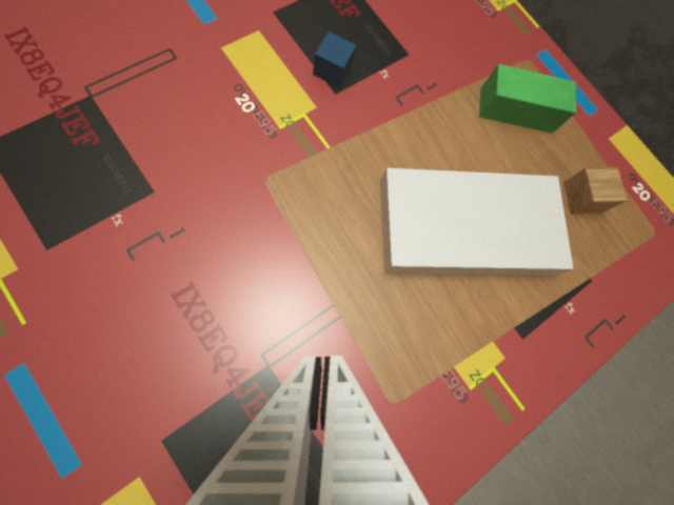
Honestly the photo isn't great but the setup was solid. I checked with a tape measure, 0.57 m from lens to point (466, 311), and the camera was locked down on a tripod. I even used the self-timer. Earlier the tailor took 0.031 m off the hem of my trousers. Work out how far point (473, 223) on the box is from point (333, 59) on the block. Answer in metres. approx. 0.295 m
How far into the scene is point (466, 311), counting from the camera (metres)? 0.57 m
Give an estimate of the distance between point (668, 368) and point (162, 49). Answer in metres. approx. 2.225 m
